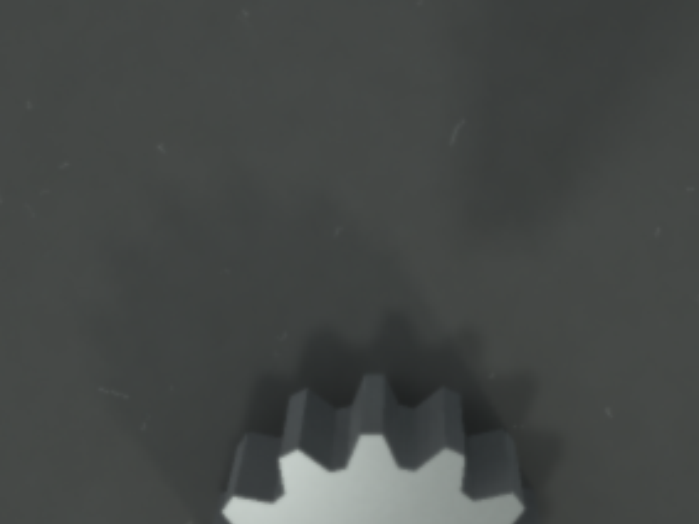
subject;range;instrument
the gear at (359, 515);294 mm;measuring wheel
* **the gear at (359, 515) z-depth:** 294 mm
